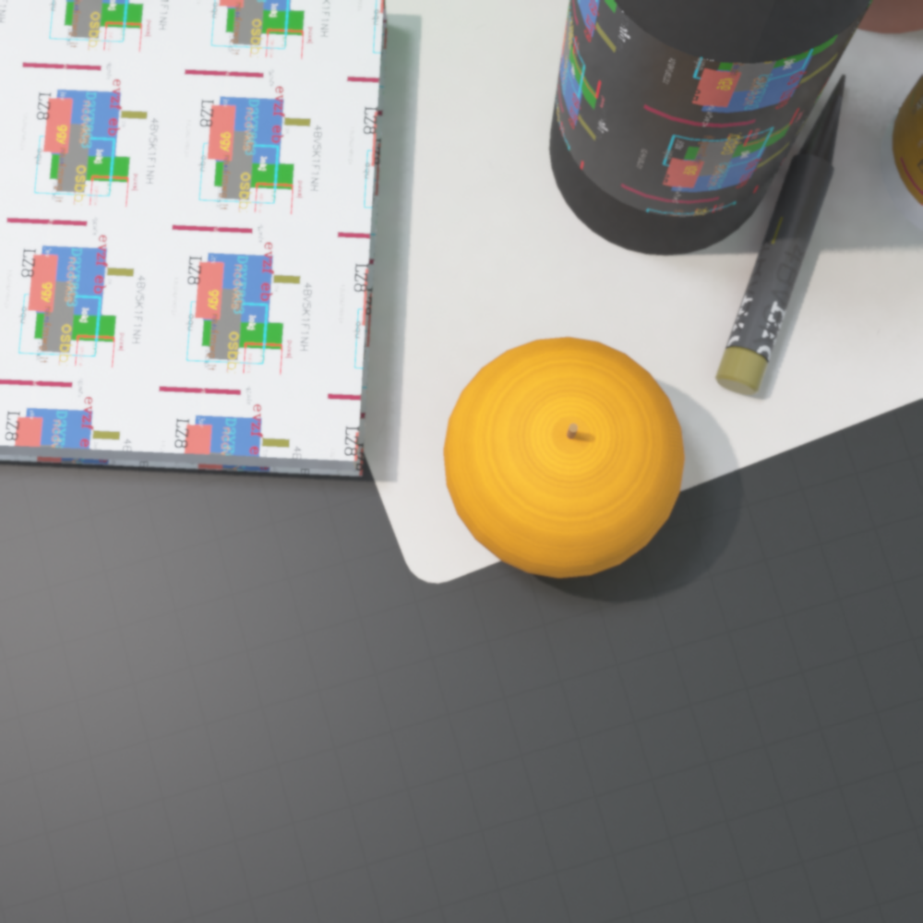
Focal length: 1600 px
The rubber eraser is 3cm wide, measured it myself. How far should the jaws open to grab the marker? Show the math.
Distance ≈ 51.9 cm
Opposite edges: (768, 225), (809, 240)
Apparent size = √((809 − 768)² + (240 − 225)²) = 44 px
Physical size = distance × apparent size / focal length = 51.9 × 44 / 1600 = 1.4 cm
